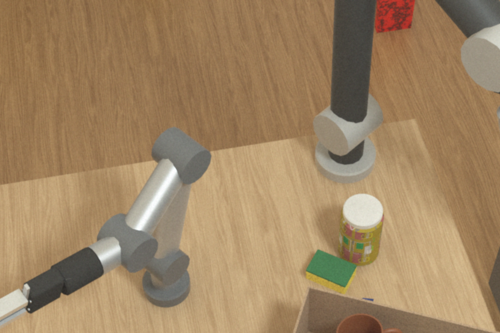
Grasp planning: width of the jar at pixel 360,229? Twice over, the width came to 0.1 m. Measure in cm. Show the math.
Actual size: about 10.0 cm (given)
No estimate is needed, so the answer is 10.0 cm.
